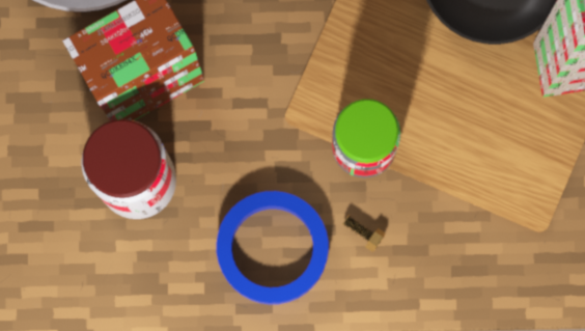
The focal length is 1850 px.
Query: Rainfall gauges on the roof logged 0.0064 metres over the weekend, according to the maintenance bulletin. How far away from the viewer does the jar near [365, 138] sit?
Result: 1.64 metres from the camera.
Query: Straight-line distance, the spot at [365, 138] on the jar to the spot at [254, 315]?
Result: Roughly 0.21 metres in a straight line.
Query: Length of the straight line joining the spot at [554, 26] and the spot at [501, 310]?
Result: Somewhere around 0.28 metres.
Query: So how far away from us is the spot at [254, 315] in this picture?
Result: That's 1.72 metres.
